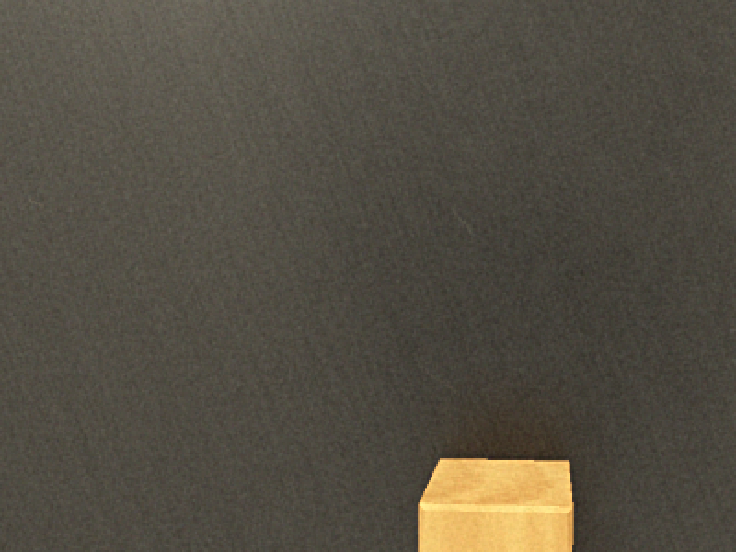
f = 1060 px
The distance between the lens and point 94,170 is 285 mm.
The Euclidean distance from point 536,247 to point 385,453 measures 66 mm.
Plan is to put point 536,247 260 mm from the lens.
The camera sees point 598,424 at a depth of 266 mm.
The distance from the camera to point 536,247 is 267 mm.
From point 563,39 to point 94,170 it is 126 mm.
